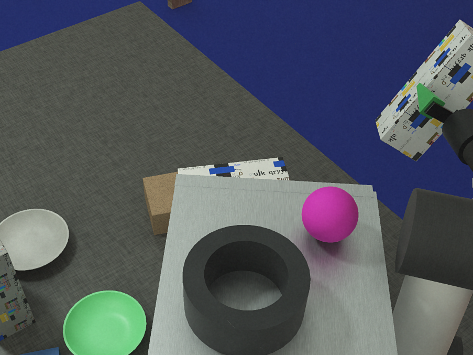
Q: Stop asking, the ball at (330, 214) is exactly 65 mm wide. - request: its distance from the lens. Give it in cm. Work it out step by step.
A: Physical span = 6.5 cm (your figure)
Opposite edges: (301, 214), (358, 214)
Apparent span = 358 − 301 = 57 px
Focal length ≈ 620 px
Distance from the camera = focal length × physical span / apparent span = 620 × 6.5 / 57 = 70.7 cm
